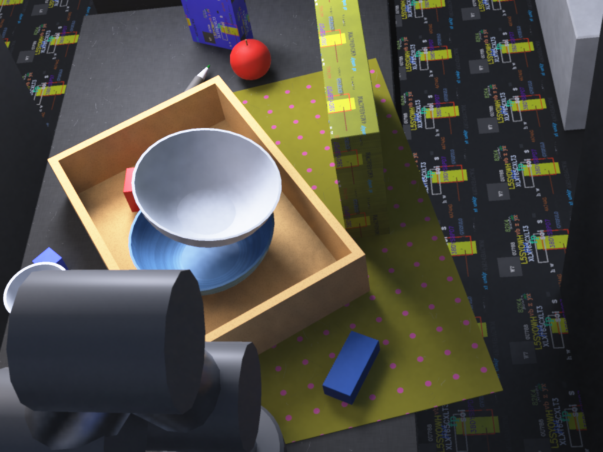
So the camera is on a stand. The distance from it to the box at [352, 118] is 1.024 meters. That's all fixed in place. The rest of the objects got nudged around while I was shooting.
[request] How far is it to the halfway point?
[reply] 0.512 meters
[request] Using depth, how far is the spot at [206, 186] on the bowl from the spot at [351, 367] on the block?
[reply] Around 0.309 meters
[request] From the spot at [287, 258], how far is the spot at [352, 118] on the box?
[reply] Around 0.216 meters
